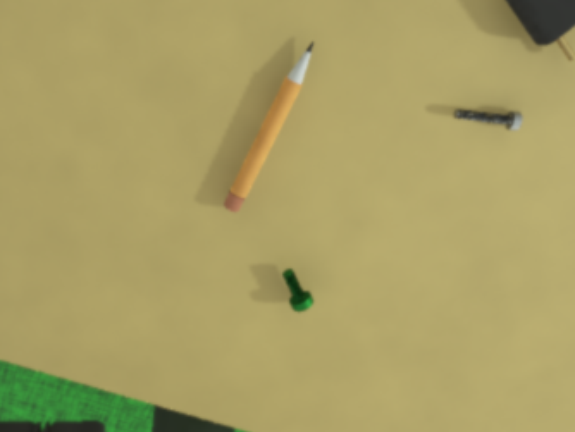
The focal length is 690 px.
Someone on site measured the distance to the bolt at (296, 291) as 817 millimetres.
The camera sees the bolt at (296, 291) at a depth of 817 millimetres.
